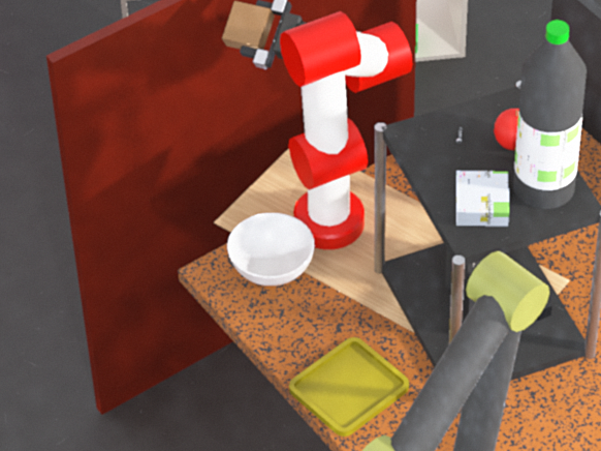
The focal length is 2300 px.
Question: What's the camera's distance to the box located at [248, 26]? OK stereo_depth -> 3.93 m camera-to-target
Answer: It's 3.93 m away.

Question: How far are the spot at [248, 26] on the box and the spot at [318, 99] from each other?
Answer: 0.32 m

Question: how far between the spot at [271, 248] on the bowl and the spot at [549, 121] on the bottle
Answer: It comes to 0.71 m.

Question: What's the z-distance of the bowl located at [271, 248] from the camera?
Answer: Depth: 3.89 m.

